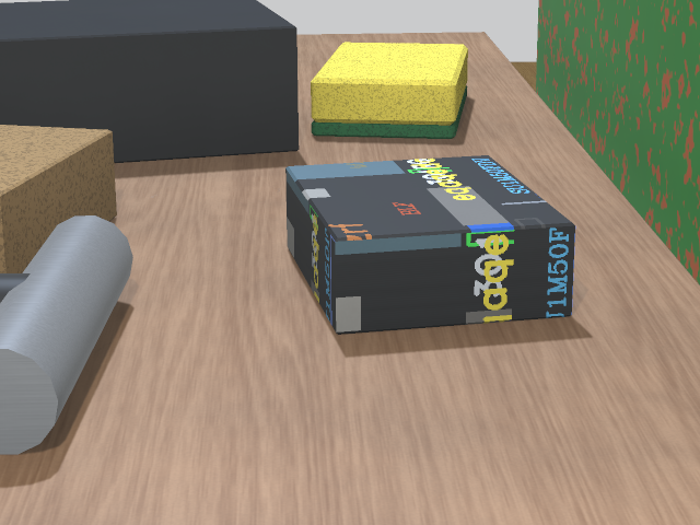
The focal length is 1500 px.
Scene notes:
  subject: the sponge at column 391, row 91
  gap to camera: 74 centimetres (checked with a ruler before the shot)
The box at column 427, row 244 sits 48 centimetres from the camera.
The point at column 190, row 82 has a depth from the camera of 70 centimetres.
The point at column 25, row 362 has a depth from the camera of 39 centimetres.
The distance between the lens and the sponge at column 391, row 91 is 74 centimetres.
